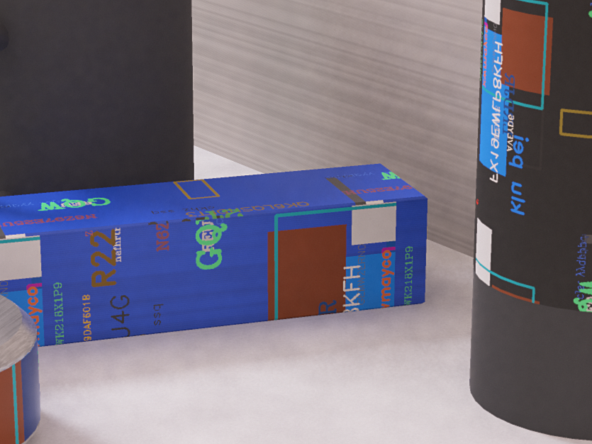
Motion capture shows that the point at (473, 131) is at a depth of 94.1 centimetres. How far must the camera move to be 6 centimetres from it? That would be 88.1 centimetres.
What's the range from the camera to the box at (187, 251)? 84.4 centimetres from the camera.
